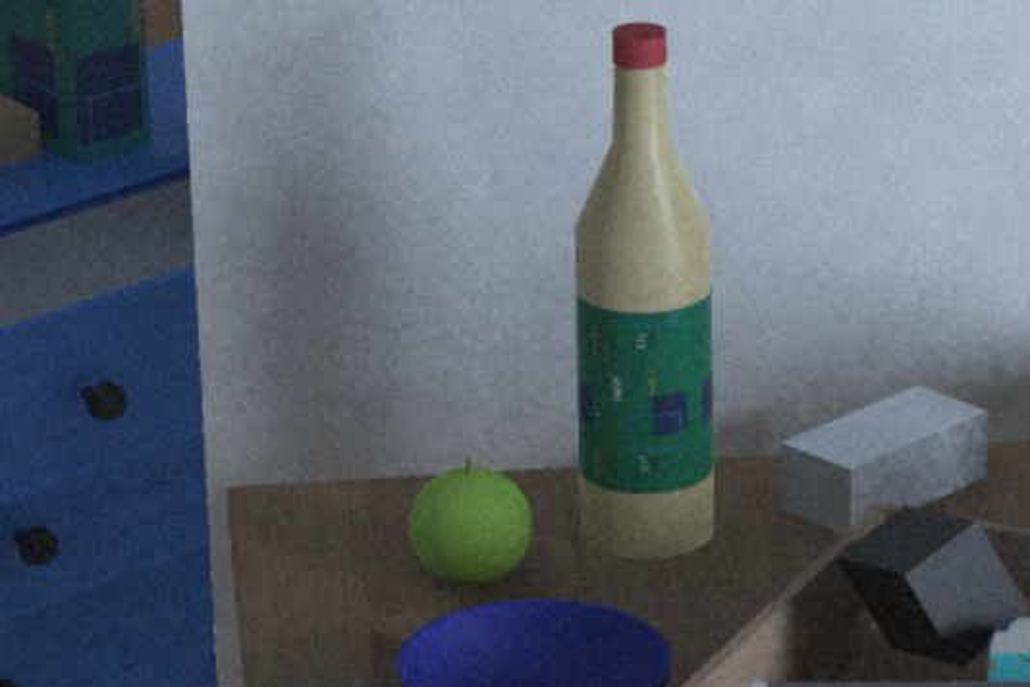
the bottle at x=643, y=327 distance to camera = 9.8 ft
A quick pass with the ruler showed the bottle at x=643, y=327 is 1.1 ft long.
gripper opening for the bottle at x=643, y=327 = 0.3 ft
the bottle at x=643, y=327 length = 1.1 ft
